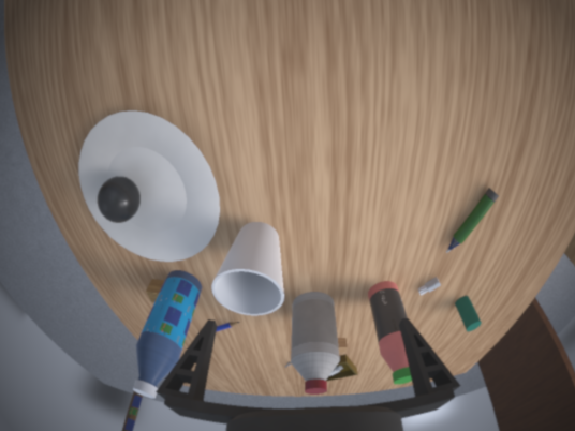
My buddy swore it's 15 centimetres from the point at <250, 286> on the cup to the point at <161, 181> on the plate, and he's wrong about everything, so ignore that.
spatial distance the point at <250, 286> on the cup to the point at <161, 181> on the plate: 17 centimetres
